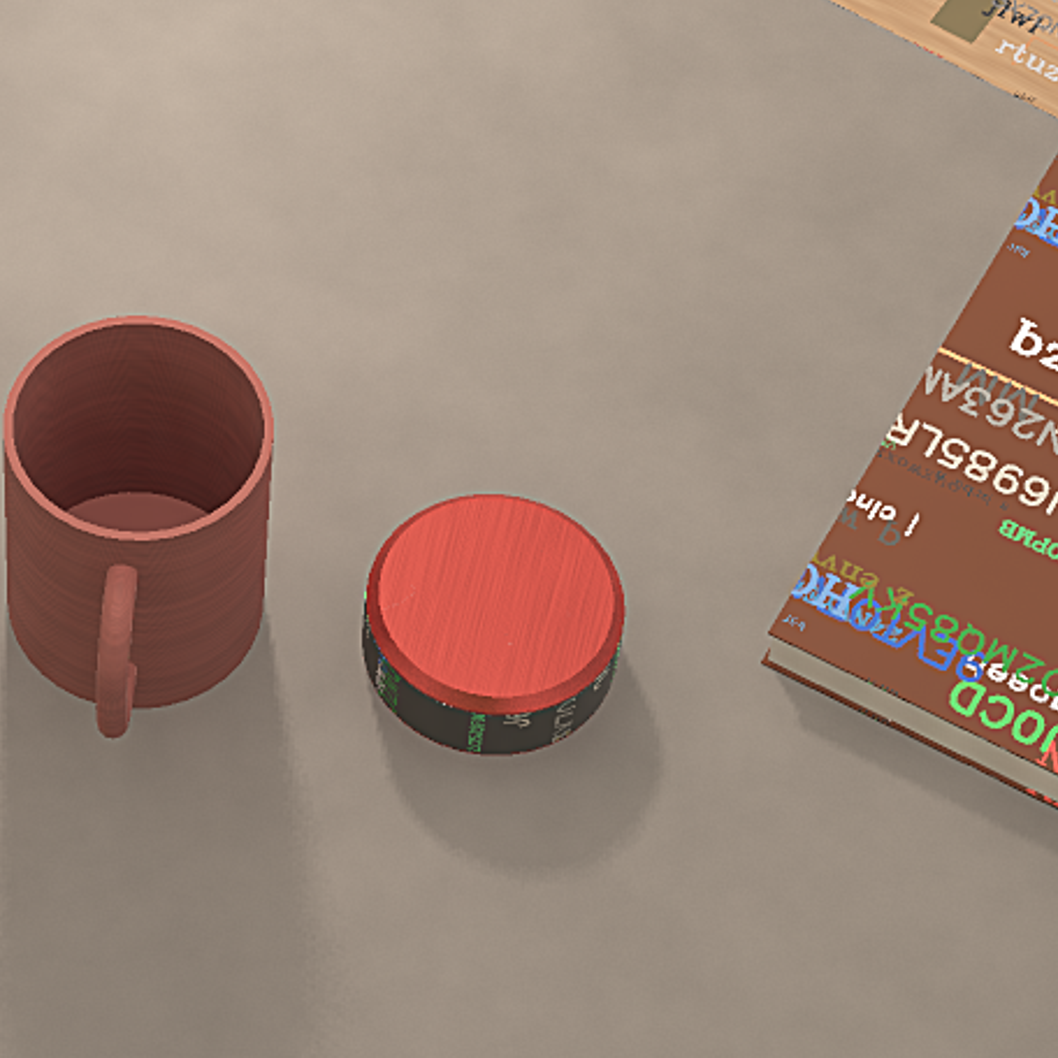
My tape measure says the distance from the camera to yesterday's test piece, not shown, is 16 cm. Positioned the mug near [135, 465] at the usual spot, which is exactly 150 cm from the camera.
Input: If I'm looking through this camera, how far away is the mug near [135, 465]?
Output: 150 cm
